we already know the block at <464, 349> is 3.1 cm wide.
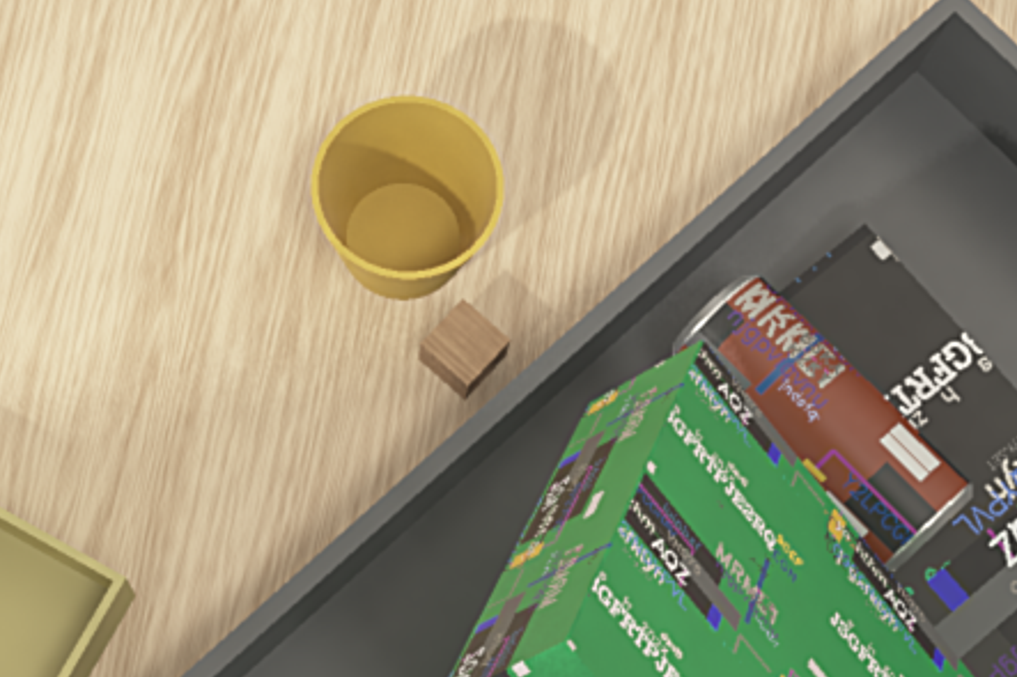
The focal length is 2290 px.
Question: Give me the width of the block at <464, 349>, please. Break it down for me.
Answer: Real span = 3.1 cm, as given
There's nothing to calculate: the width is 3.1 cm.
